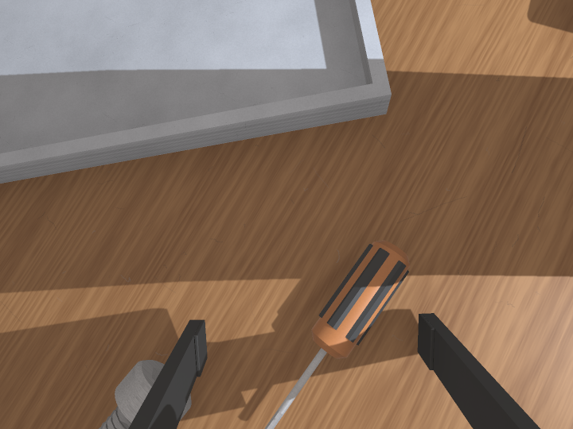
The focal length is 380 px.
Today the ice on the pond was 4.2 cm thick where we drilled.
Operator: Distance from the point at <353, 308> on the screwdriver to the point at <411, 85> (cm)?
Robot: About 12.3 cm
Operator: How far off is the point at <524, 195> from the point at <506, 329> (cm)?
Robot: About 6.4 cm
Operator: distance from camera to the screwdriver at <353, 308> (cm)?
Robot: About 16.1 cm
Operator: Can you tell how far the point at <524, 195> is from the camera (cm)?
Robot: About 18.2 cm
